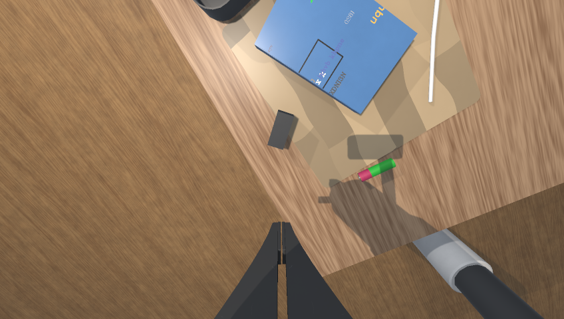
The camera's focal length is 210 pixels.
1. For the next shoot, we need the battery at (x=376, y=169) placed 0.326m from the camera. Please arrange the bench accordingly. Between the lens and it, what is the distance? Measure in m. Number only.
0.382
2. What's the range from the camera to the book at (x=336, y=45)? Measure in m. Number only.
0.31
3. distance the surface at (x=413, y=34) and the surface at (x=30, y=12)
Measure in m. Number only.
1.472
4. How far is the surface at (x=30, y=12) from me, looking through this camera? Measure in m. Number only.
0.908
